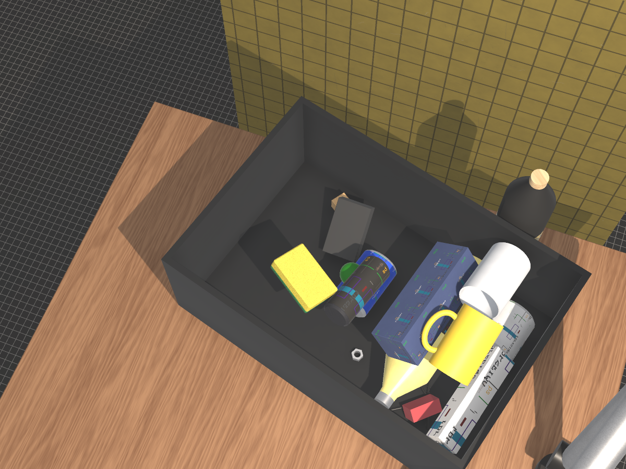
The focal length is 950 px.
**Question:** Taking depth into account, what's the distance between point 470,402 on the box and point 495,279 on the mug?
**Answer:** about 0.21 meters

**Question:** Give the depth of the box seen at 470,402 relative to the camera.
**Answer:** about 1.58 meters

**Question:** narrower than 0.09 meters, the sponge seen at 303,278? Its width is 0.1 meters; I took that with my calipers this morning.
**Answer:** no

